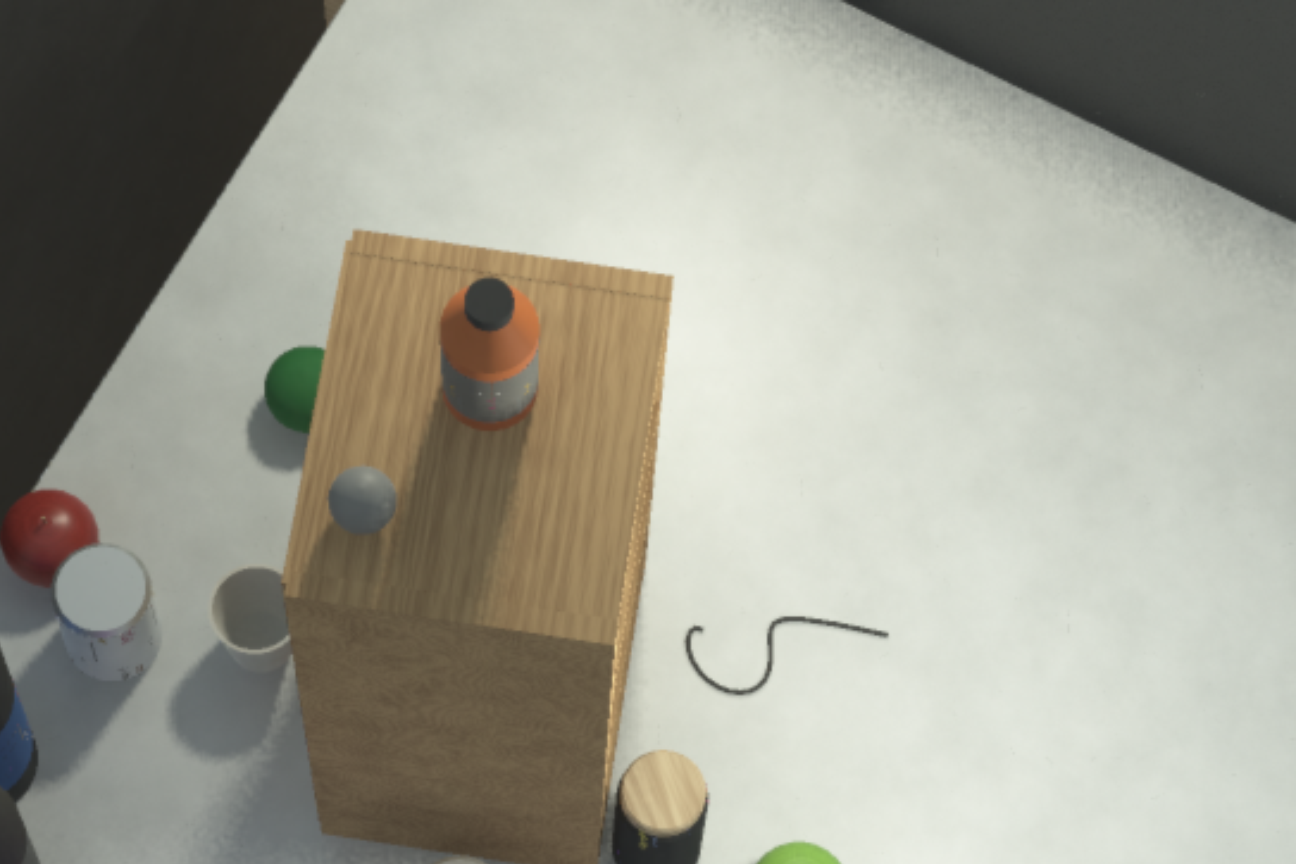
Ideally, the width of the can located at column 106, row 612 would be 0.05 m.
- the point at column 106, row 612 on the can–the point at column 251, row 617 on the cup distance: 0.15 m
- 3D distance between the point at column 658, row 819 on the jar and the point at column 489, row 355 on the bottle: 0.52 m
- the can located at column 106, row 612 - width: 0.07 m
